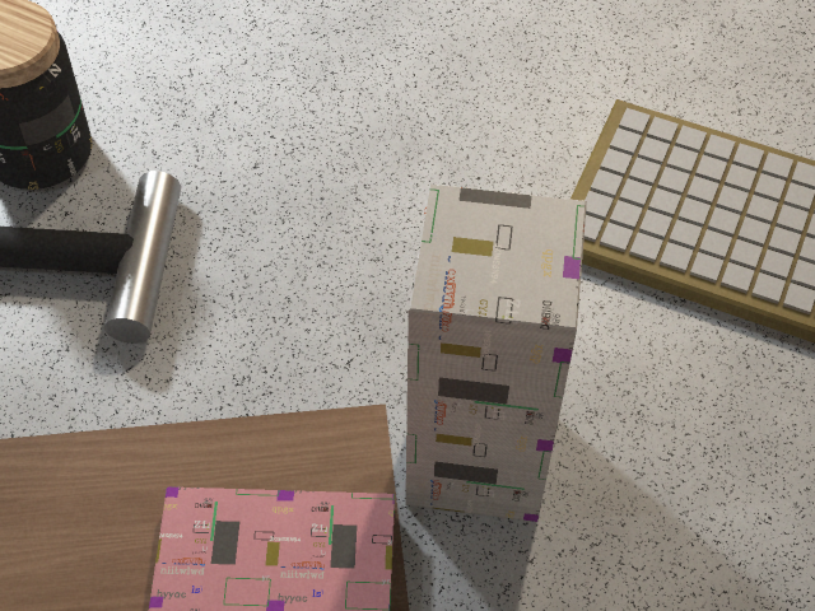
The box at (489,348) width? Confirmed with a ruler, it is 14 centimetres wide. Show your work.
True size ≈ 14.0 cm (from the question)
No estimate is needed, so the answer is 14.0 cm.
